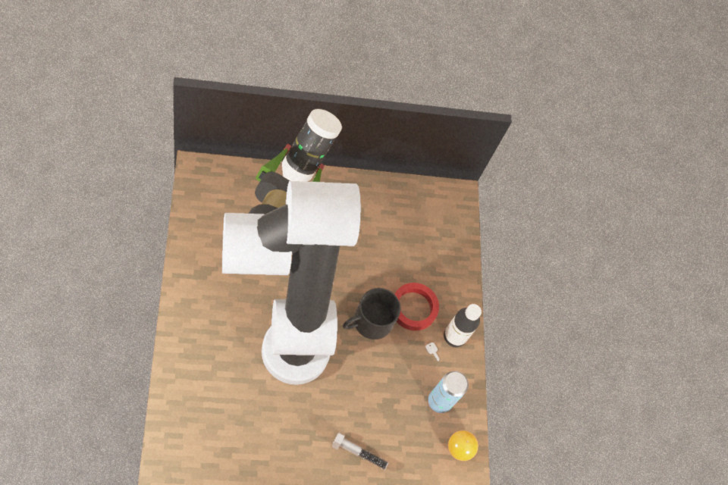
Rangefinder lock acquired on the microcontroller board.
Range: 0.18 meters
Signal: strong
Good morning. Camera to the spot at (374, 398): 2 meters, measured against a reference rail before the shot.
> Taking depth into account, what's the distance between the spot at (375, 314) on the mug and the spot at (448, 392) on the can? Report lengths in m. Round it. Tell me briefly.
It comes to 0.3 meters.
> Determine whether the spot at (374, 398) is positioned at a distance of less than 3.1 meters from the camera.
Yep
